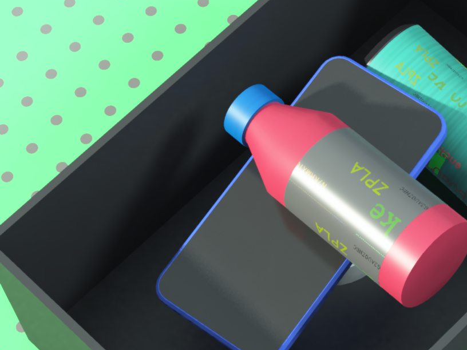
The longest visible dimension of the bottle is 14 centimeters.
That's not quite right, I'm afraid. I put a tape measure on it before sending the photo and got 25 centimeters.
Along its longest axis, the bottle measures 25 centimeters.
